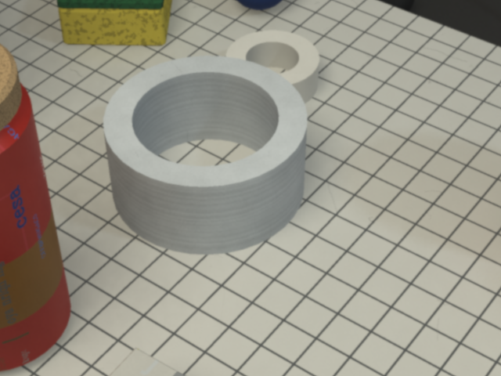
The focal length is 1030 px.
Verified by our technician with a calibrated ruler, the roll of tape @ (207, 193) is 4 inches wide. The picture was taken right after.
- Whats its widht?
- 4 inches
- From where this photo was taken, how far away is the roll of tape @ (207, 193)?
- 20 inches.
